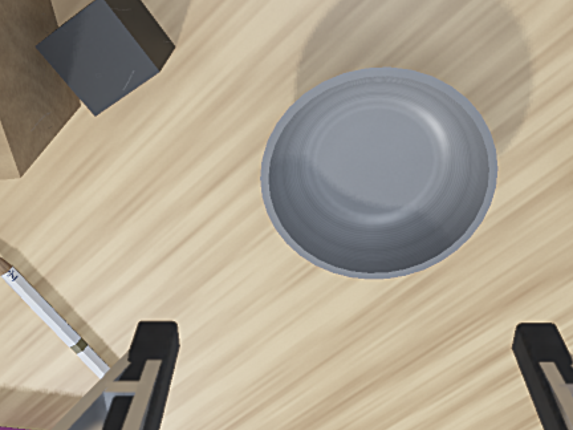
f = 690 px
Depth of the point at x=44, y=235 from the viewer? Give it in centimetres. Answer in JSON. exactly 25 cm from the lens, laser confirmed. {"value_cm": 25}
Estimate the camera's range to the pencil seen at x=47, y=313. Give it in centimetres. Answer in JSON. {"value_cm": 26.1}
